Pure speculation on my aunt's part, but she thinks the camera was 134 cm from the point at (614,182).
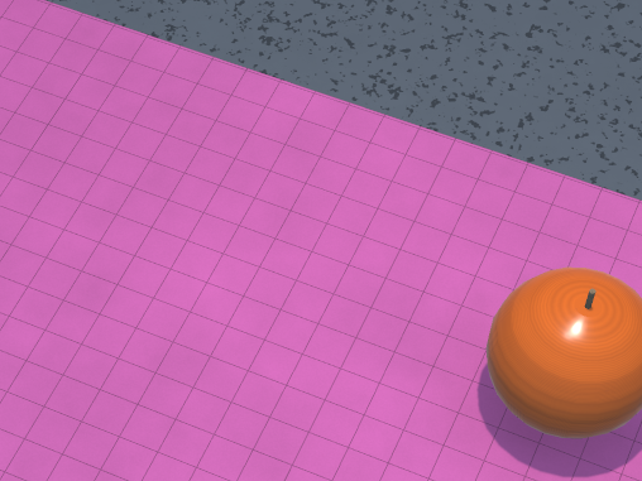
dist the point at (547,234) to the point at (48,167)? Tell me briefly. roughly 23 cm
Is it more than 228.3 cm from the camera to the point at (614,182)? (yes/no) No
